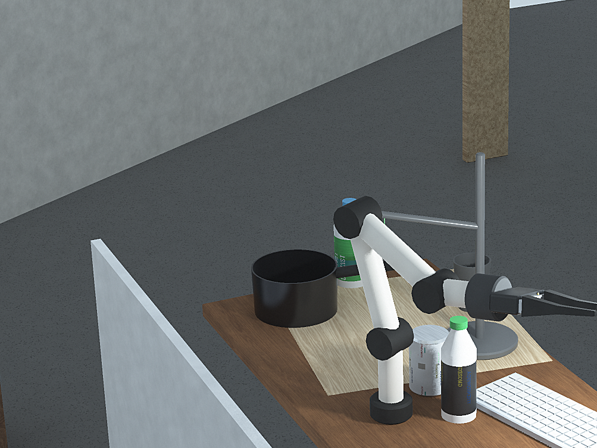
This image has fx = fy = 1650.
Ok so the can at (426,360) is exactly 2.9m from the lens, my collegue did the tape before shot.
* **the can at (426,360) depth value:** 2.9m
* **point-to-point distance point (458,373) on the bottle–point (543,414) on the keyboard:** 0.16m
